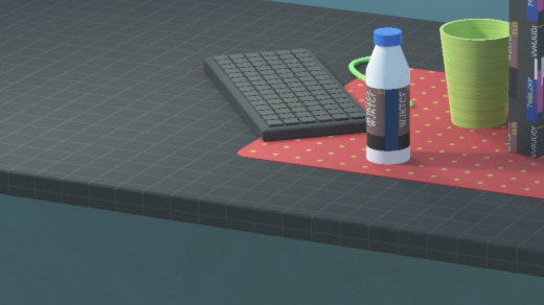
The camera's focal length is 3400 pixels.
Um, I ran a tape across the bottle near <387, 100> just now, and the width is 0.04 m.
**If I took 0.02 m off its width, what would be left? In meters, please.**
0.02 m.

